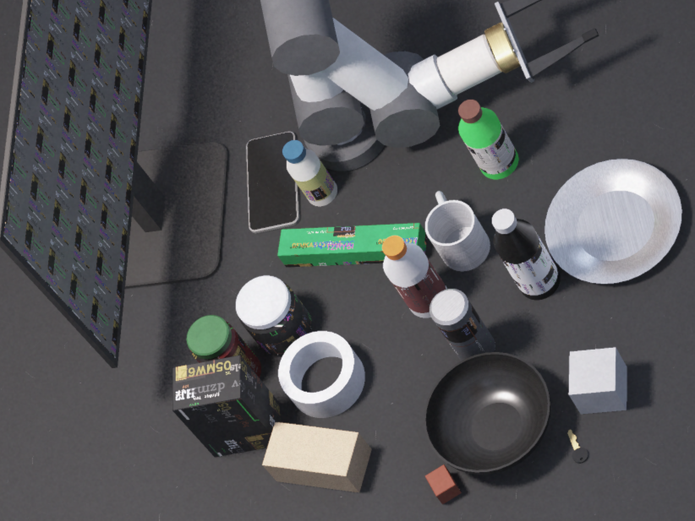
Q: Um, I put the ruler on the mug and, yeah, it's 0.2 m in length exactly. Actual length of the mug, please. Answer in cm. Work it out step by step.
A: Actual size ≈ 20.0 cm (from the question)
No estimate is needed, so the answer is 20.0 cm.
